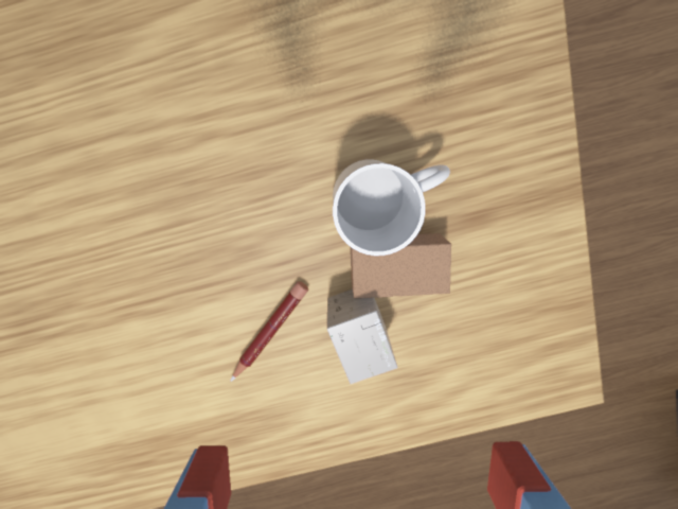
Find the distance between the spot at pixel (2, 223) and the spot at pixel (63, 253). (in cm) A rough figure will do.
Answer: I get 7 centimetres.
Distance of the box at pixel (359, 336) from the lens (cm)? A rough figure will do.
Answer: Around 38 centimetres.
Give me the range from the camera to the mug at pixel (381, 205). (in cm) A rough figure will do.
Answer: 43 centimetres or so.
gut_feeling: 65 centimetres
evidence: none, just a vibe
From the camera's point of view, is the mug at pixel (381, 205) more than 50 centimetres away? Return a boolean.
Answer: false
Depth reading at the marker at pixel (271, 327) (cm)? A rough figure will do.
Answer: Roughly 45 centimetres from the viewpoint.
